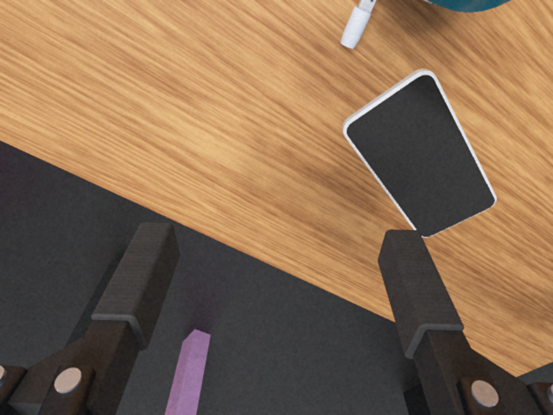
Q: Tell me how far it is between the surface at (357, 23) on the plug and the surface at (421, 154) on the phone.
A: 4.4 inches.
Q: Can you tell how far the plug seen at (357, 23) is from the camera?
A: 7.9 inches.
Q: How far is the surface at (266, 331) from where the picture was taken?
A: 80 inches.
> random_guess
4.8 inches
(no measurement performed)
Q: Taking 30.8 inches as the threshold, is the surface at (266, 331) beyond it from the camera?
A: Yes.
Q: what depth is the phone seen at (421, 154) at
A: 10.2 inches.
